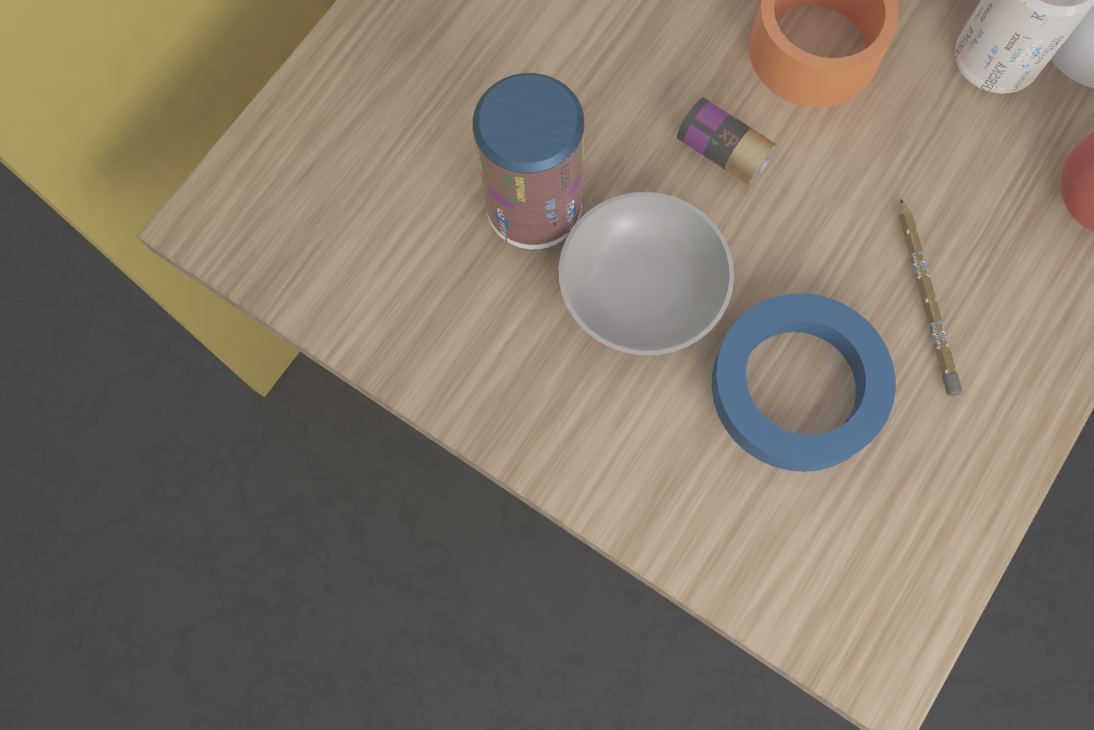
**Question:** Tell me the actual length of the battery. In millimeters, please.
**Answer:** Roughly 64 millimeters

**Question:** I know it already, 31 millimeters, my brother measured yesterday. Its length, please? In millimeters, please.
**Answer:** 31 millimeters

